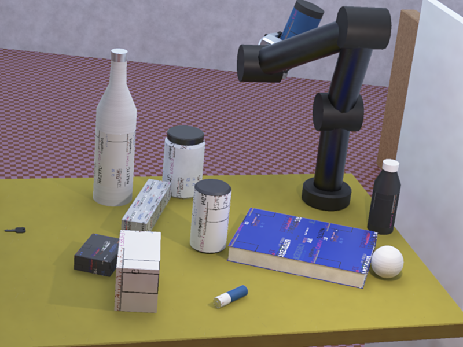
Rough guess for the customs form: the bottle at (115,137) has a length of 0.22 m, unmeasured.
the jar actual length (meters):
0.15
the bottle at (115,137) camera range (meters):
1.91
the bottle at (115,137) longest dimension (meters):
0.31
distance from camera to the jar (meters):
1.99
